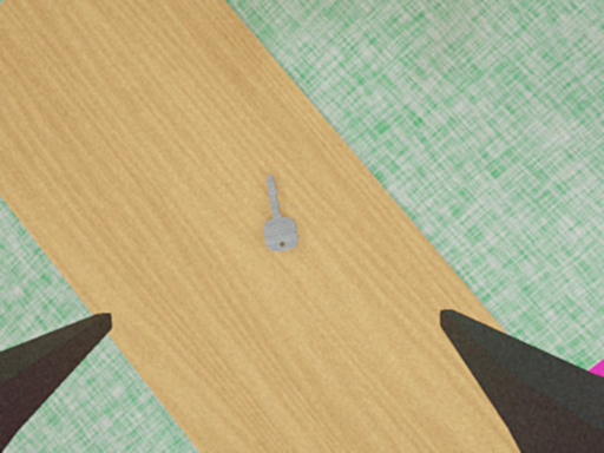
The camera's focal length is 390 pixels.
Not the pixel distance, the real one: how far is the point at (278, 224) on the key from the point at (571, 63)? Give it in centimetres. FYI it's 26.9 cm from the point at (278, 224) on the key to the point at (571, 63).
26.9 cm.
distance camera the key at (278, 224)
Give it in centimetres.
33.4 cm.
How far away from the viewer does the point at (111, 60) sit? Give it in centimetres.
35.3 cm.
